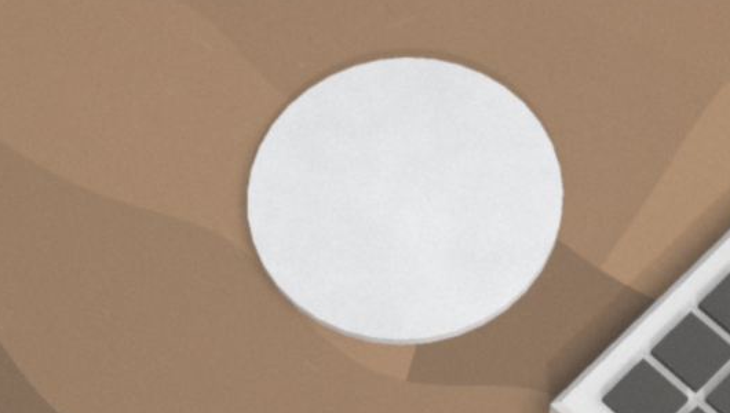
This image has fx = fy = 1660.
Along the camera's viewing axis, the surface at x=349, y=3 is 0.525 m out.
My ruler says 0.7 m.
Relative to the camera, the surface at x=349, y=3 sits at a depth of 0.7 m.
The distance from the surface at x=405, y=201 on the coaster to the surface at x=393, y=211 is 0.006 m.
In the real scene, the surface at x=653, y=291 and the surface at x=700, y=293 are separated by 0.026 m, point to point.
